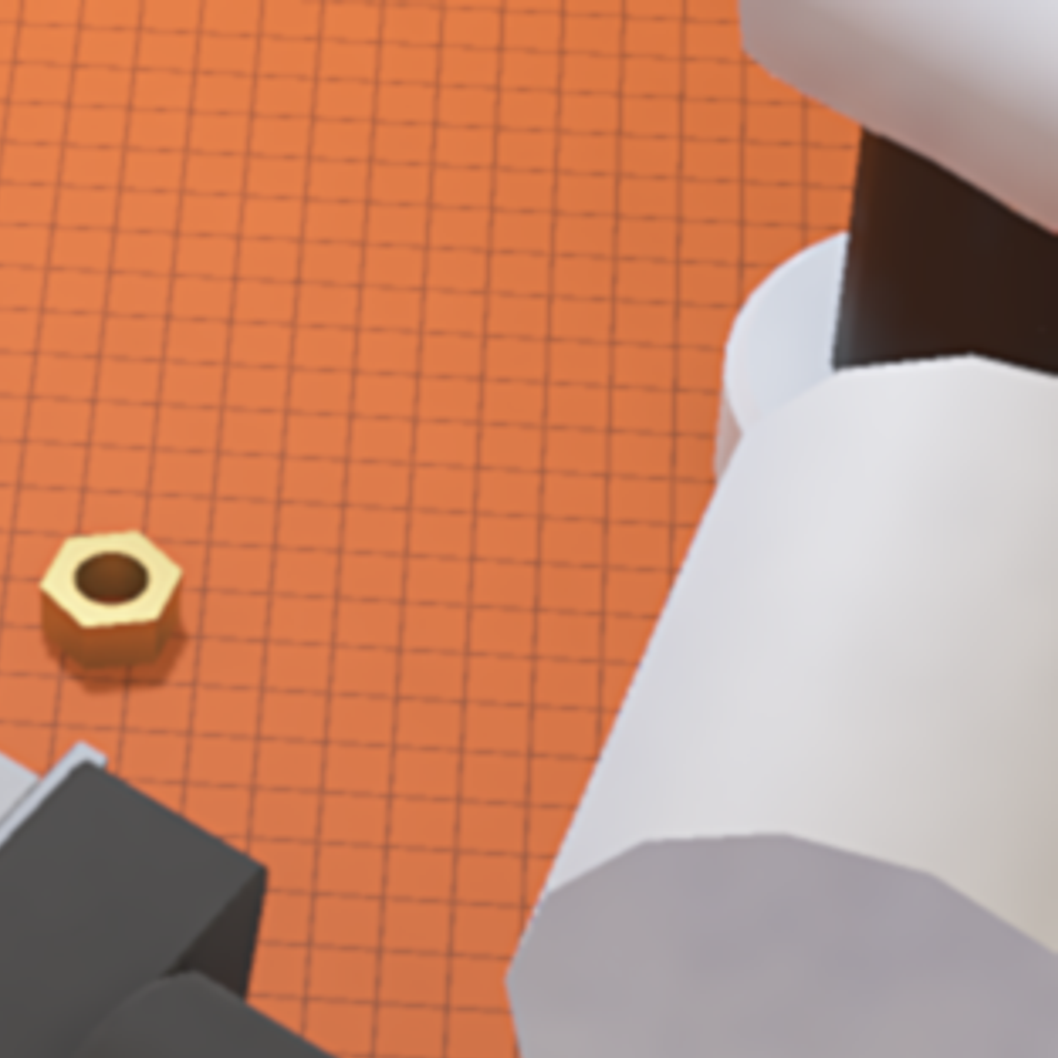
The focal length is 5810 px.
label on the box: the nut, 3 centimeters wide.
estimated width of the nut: 3 centimeters
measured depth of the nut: 127 centimeters
